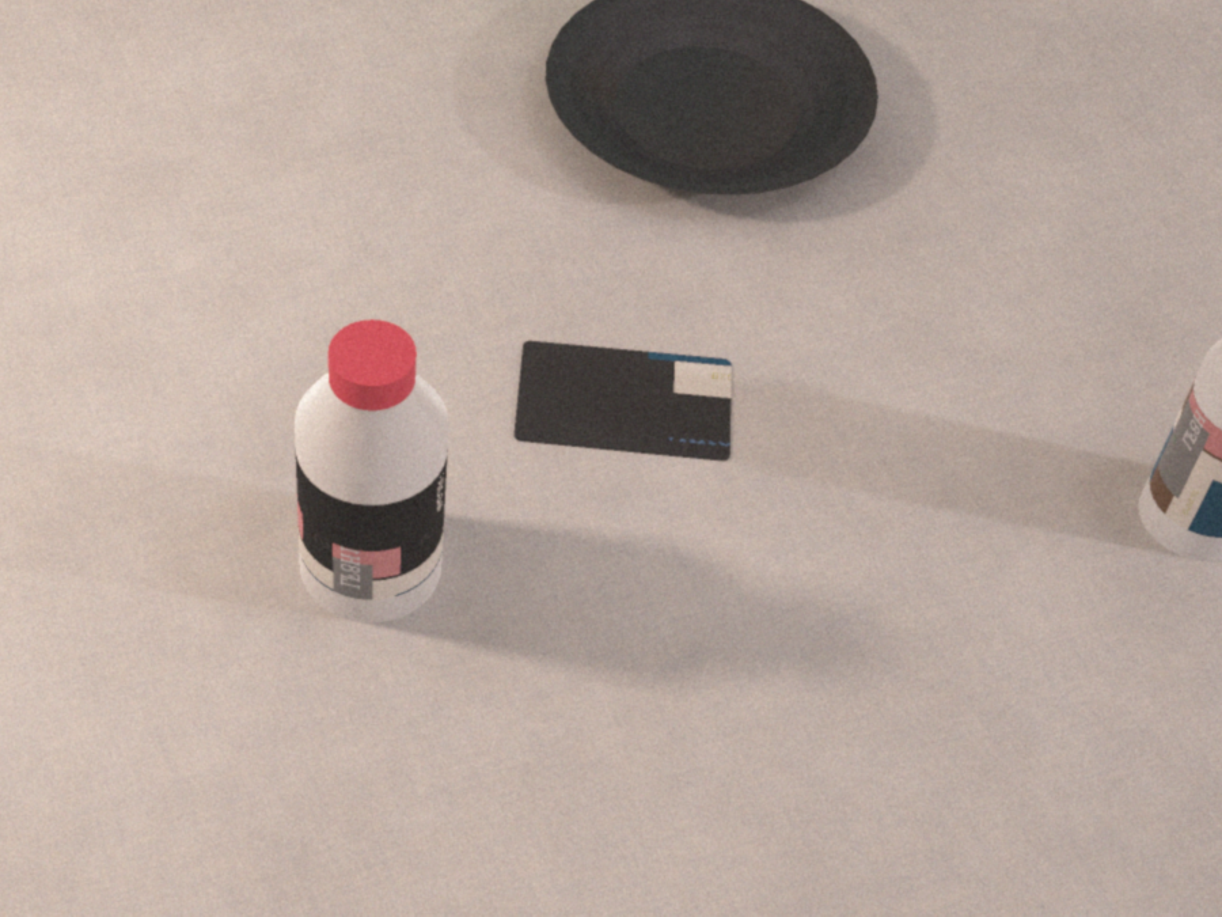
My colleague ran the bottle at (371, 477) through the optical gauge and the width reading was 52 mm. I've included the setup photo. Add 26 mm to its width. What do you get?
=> 78 mm
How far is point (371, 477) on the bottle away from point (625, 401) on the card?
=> about 171 mm
